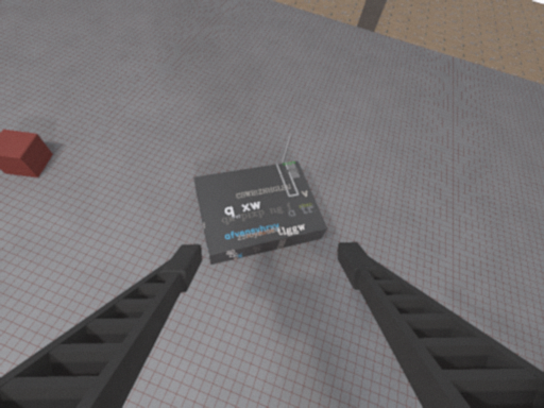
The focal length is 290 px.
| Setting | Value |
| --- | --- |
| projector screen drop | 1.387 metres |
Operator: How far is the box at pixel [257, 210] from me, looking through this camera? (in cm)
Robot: about 38.6 cm
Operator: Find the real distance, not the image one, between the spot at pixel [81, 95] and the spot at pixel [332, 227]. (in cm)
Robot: about 48.1 cm
